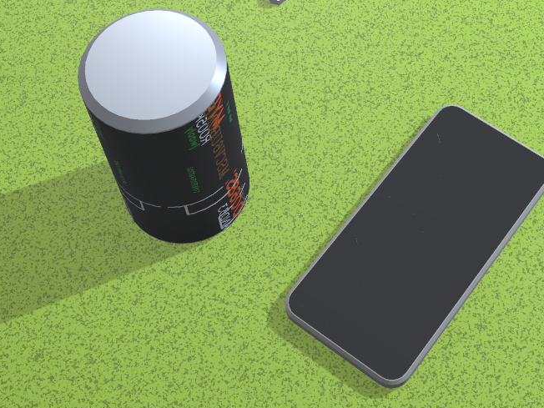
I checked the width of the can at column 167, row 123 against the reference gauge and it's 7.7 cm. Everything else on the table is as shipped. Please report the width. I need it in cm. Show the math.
Real size: about 7.7 cm (as stated)
There's nothing to calculate: the width is 7.7 cm.
